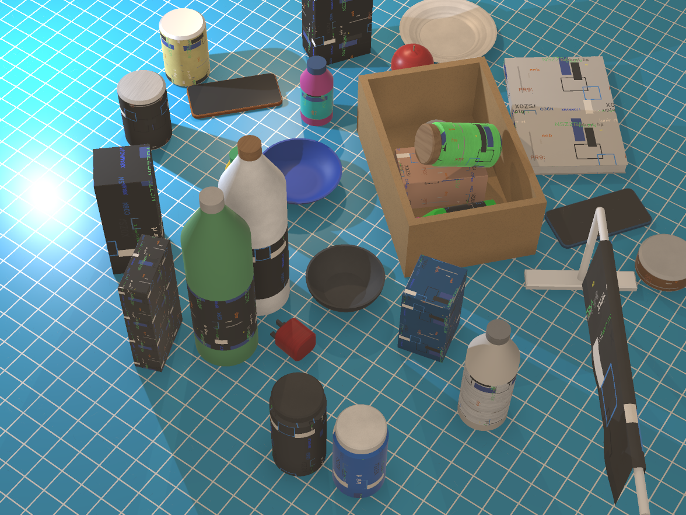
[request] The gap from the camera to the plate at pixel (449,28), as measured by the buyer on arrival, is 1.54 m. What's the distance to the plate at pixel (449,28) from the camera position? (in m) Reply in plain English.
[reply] You said it's 1.54 m.
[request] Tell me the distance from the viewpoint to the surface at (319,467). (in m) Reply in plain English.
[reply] 1.17 m from the camera.
